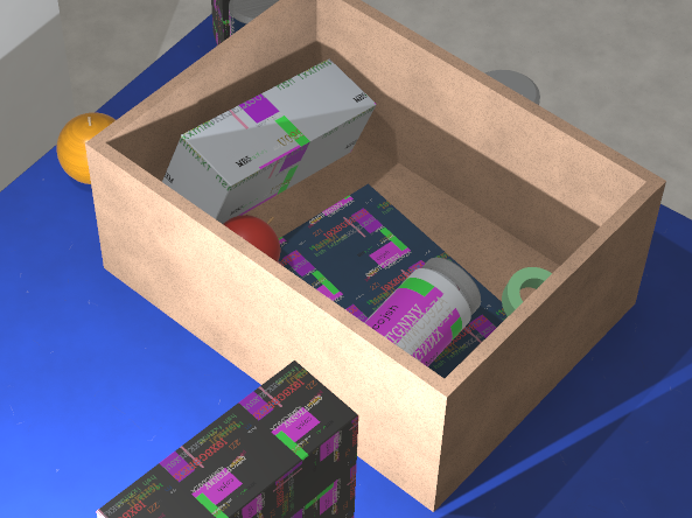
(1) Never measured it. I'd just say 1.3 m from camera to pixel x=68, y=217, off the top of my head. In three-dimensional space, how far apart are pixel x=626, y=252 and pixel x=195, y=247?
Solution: As the crow flies, pixel x=626, y=252 to pixel x=195, y=247 is 0.37 m.
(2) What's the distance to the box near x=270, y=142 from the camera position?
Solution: The range from the camera to the box near x=270, y=142 is 1.47 m.
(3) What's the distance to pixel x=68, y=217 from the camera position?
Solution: Pixel x=68, y=217 sits 1.57 m from the camera.
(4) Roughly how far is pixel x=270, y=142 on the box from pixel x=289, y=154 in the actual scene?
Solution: Pixel x=270, y=142 on the box and pixel x=289, y=154 are 0.02 m apart.
